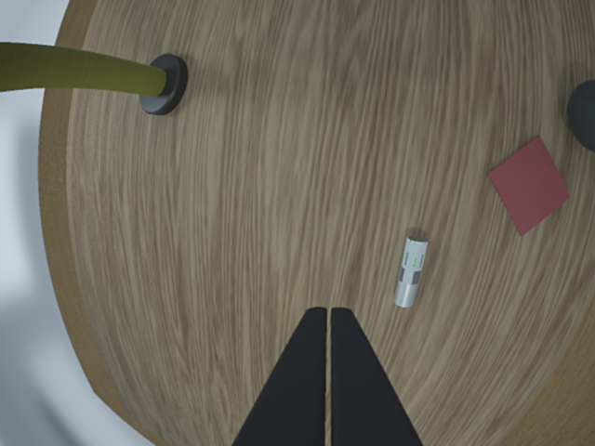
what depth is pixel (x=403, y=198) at That's 247mm.
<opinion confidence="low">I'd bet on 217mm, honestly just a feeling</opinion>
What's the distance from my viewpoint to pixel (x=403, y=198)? Roughly 247mm.
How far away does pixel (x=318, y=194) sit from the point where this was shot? The camera is 277mm from pixel (x=318, y=194).
